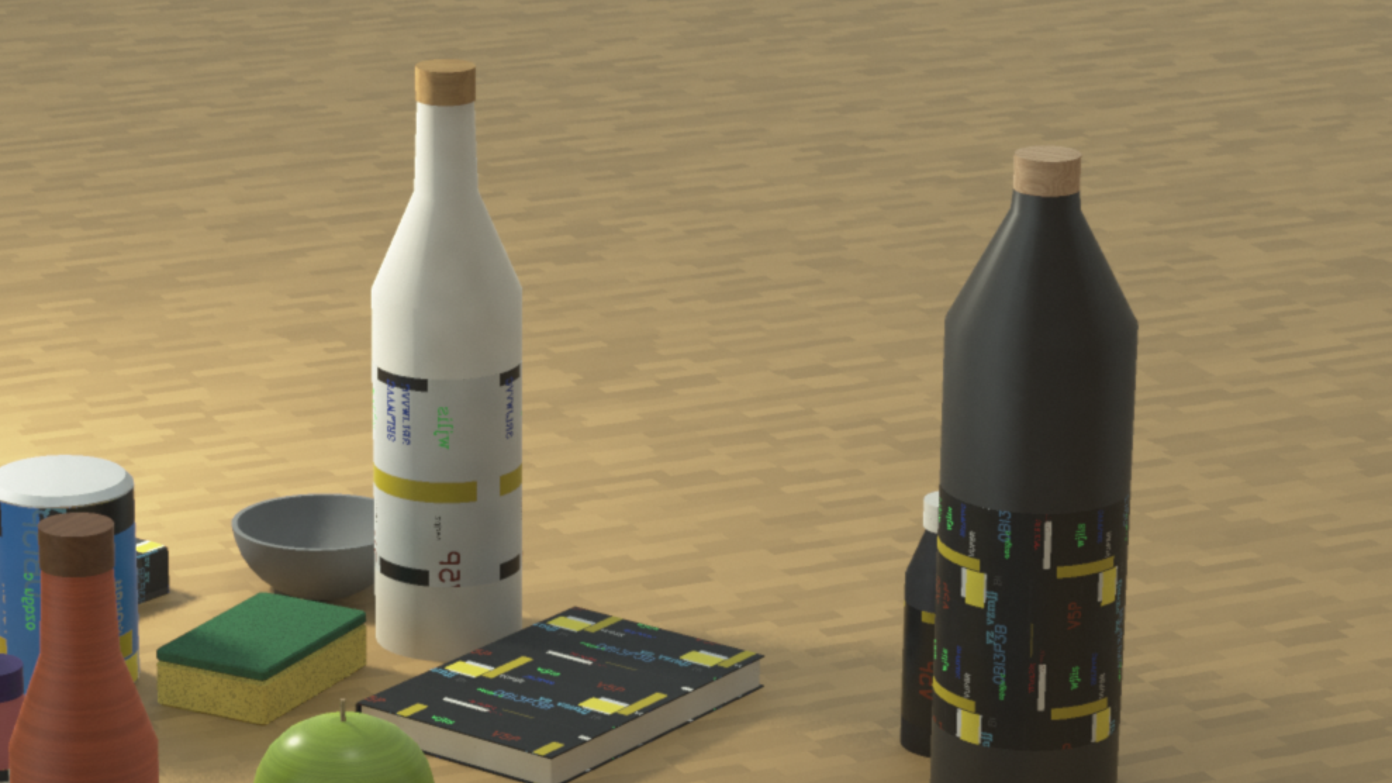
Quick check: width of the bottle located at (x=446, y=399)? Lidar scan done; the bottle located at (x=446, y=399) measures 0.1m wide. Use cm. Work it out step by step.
Physical span ≈ 10.0 cm (from the question)
There's nothing to calculate: the width is 10.0 cm.
